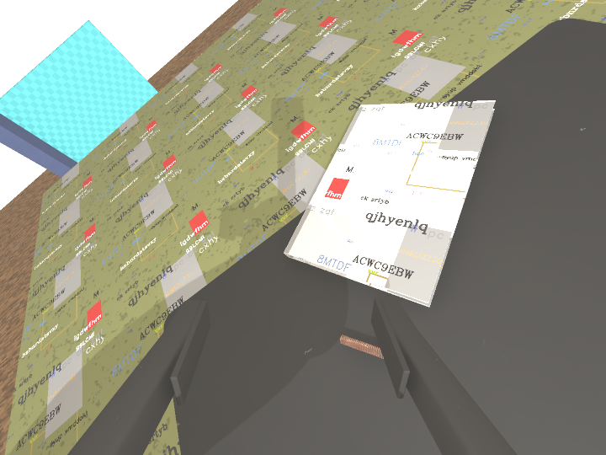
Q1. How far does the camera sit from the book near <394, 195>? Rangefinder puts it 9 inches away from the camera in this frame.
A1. 9 inches.

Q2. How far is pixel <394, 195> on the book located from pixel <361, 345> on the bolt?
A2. ~4.6 inches.

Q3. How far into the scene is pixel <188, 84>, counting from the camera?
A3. ~22.4 inches.

